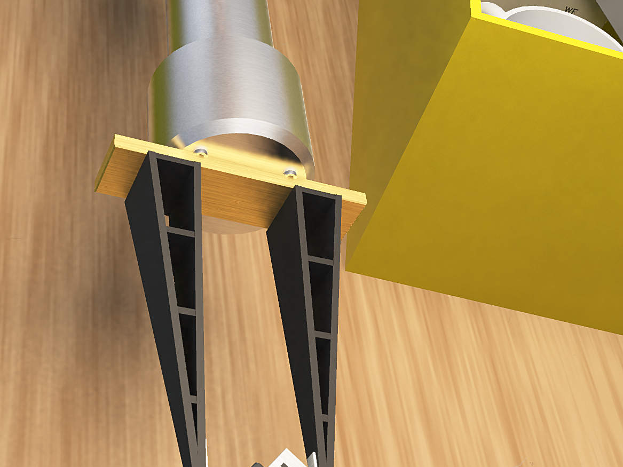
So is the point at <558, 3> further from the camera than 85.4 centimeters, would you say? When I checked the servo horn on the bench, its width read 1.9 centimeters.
No.
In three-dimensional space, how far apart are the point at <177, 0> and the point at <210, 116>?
8.7 centimeters.
